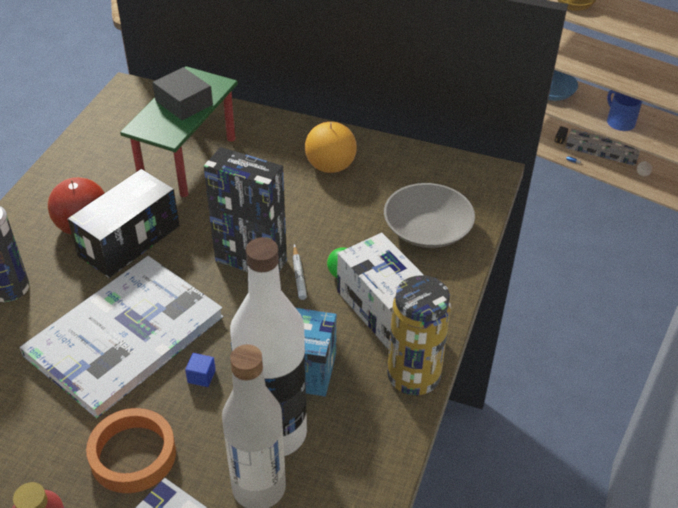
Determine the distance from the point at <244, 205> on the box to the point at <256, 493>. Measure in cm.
I'd say 36.8 centimetres.
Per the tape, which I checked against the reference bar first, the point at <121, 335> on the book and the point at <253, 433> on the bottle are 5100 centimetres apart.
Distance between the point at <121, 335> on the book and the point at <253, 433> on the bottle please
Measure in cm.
I think there's been a mix-up: it looks like 32.1 centimetres, not 5100 centimetres.
